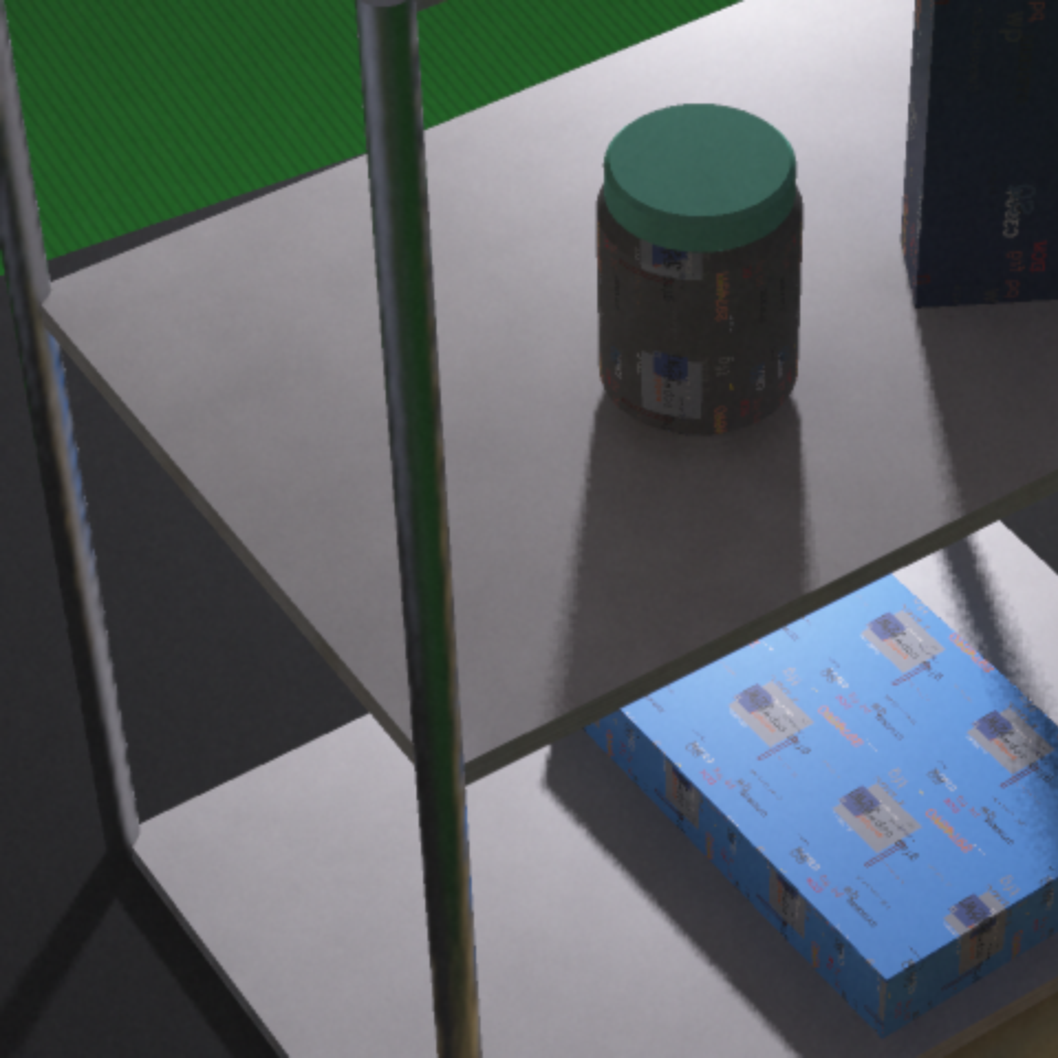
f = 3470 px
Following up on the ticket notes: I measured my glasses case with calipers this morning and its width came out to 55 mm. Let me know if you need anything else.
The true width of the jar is 66 mm.
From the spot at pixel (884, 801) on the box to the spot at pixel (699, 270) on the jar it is 347 mm.
